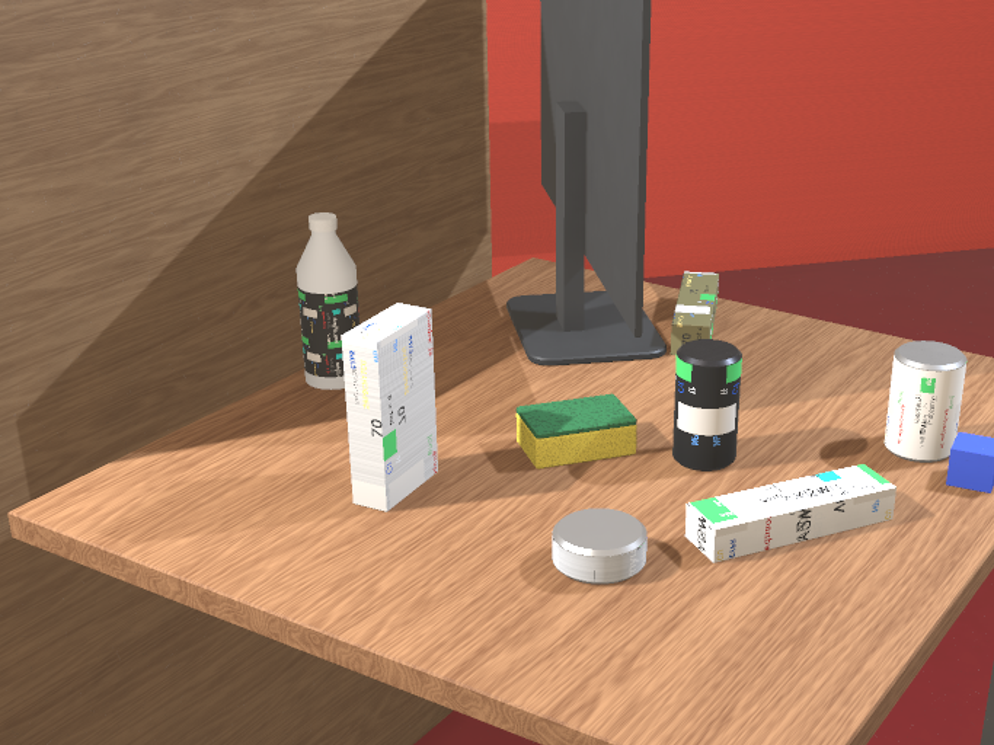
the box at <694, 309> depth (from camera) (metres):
1.81
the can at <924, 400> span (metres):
0.12
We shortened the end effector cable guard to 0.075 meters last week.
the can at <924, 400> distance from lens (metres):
1.5
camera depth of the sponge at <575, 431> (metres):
1.5
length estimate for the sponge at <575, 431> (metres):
0.12
